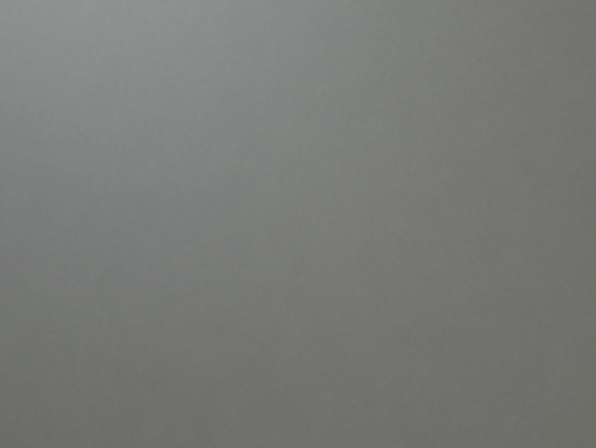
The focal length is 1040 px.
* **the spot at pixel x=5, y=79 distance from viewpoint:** 220 millimeters
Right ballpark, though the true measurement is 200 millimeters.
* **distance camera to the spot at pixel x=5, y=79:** 200 millimeters
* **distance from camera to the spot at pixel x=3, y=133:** 198 millimeters
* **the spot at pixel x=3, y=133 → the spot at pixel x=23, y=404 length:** 51 millimeters
